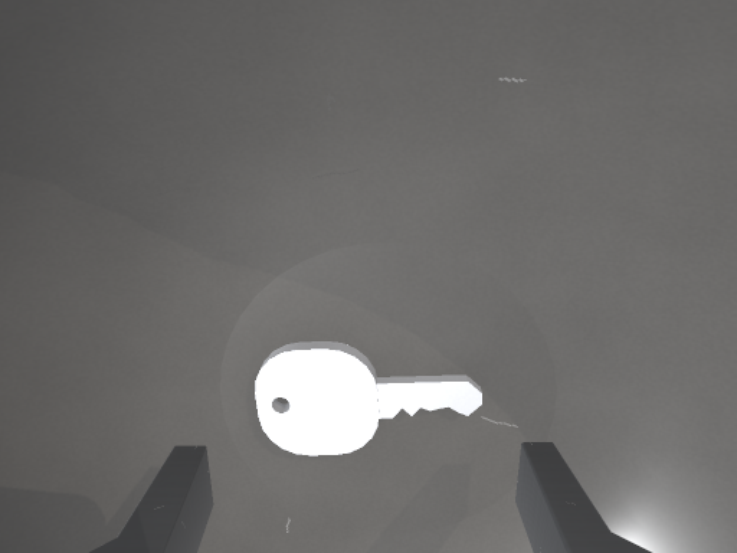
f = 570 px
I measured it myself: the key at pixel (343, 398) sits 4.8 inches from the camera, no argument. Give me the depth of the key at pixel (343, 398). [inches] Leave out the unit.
4.8
